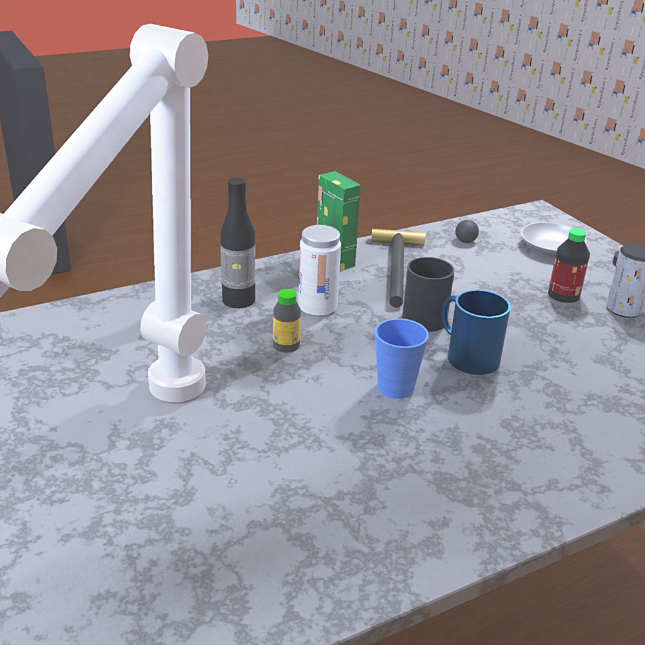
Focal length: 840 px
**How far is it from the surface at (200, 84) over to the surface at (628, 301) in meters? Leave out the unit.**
3.86

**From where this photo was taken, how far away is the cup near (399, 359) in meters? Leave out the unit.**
1.24

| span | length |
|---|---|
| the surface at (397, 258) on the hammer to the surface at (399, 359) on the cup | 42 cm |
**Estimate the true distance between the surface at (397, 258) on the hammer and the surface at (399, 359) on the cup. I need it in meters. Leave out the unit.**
0.42

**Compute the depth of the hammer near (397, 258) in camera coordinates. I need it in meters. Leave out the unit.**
1.59

